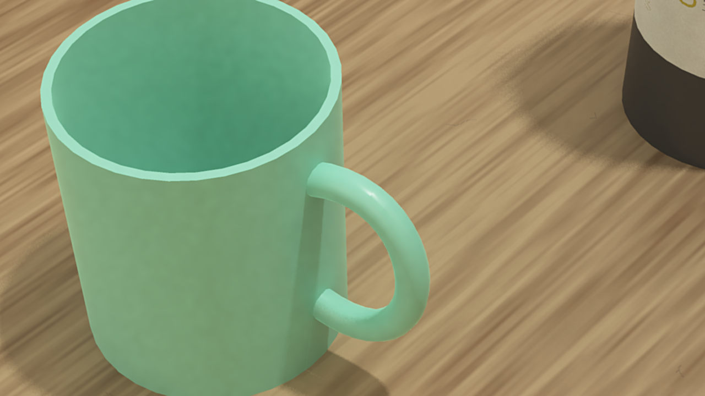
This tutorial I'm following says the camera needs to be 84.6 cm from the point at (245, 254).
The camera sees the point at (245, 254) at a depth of 40.1 cm.
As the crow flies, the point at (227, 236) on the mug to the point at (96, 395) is 8.5 cm.
